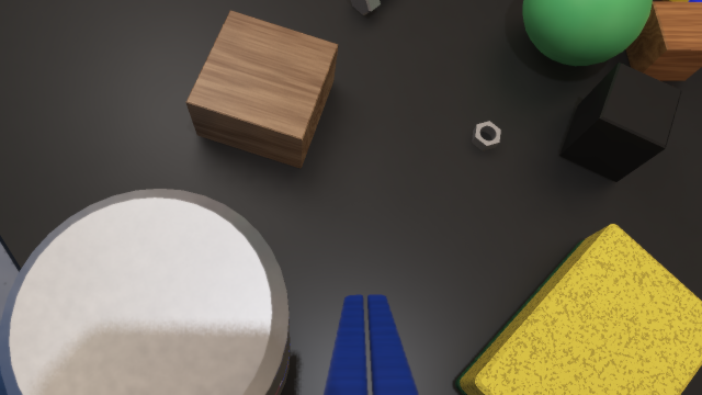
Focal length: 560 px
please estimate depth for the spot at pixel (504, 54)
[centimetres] Along the camera's viewing axis, the spot at pixel (504, 54) is 31.4 cm out.
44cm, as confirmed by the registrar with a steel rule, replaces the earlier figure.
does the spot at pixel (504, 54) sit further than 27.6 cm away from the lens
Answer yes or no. yes
